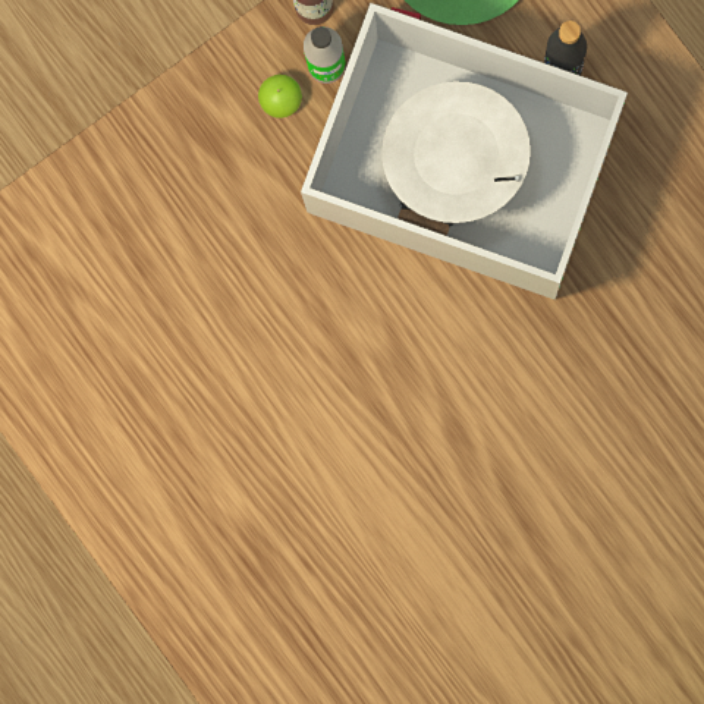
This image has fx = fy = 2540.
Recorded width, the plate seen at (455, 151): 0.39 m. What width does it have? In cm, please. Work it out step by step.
Real size = 39.0 cm (from the question)
Answer: 39.0 cm
